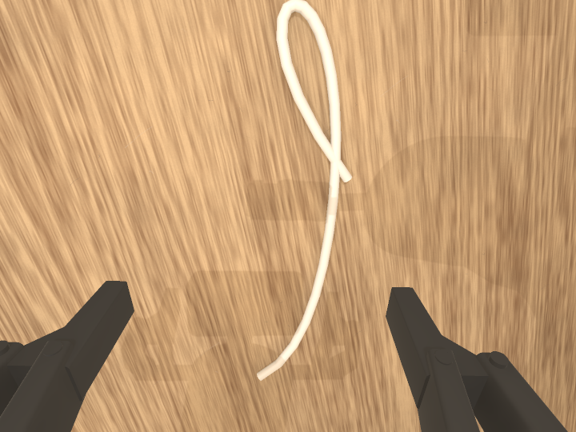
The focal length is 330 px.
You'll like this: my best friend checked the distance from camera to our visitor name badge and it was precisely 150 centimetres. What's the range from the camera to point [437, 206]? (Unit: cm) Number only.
24.3

